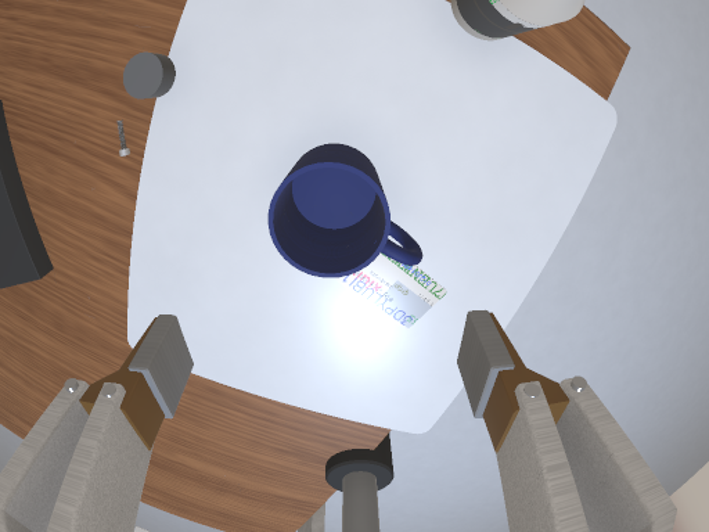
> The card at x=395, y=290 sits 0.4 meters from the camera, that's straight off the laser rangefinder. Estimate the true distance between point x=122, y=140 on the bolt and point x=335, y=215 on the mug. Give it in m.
approximately 0.239 meters
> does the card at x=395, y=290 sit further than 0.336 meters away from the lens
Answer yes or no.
yes
